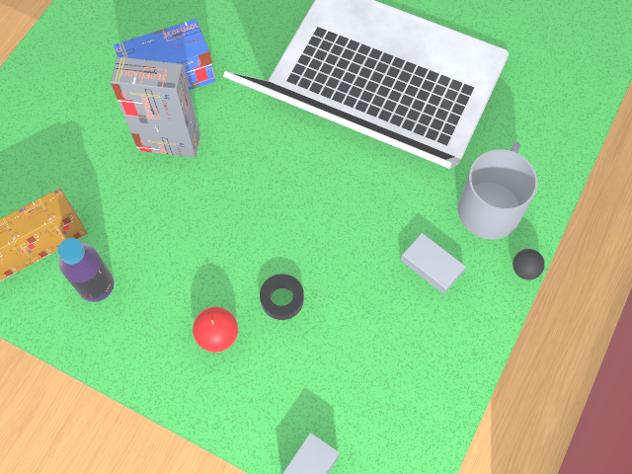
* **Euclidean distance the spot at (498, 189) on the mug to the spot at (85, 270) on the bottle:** 59 cm
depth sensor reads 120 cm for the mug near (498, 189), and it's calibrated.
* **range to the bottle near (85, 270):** 105 cm
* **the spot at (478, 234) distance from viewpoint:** 117 cm
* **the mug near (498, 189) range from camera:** 120 cm
